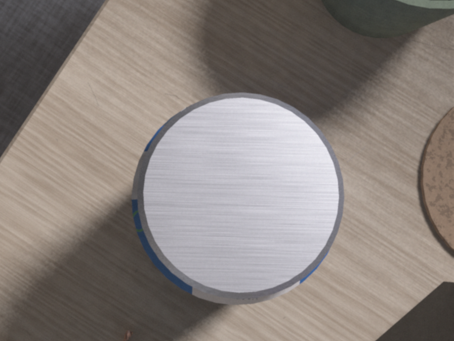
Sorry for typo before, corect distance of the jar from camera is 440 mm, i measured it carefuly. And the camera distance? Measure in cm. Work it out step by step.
Distance from the camera = 44.0 cm (given)
There's nothing to calculate: the depth is 44.0 cm.
